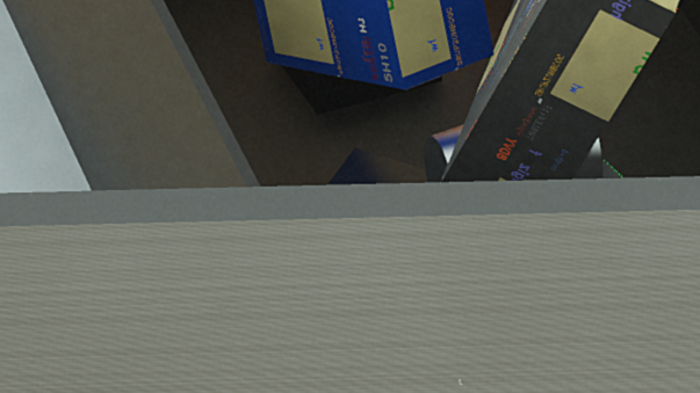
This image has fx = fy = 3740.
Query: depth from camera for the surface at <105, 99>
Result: 2.07 m
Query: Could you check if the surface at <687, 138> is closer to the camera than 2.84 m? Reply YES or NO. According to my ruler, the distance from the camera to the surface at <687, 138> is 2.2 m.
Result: YES
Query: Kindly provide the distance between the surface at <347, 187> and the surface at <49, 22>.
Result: 0.75 m
